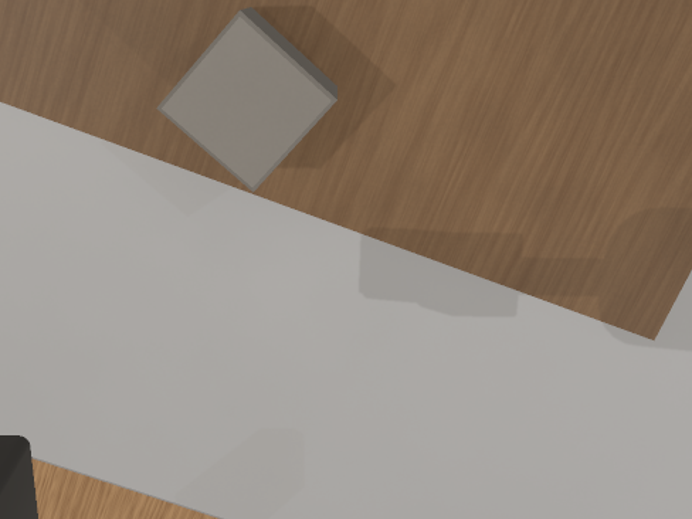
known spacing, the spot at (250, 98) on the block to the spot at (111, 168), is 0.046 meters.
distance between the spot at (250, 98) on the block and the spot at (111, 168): 0.046 meters
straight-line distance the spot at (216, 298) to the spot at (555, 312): 0.079 meters
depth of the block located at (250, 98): 0.158 meters
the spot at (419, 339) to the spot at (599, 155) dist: 0.059 meters
